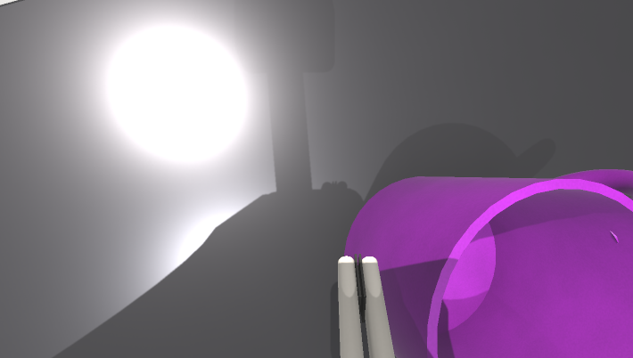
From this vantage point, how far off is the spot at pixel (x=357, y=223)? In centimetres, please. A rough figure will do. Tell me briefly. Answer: Around 19 centimetres.
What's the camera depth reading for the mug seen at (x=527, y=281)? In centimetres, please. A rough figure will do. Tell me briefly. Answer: The camera is 18 centimetres from the mug seen at (x=527, y=281).
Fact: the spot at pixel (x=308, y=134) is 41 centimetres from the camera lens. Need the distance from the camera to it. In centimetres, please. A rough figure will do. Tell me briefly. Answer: The camera is 41 centimetres from the spot at pixel (x=308, y=134).
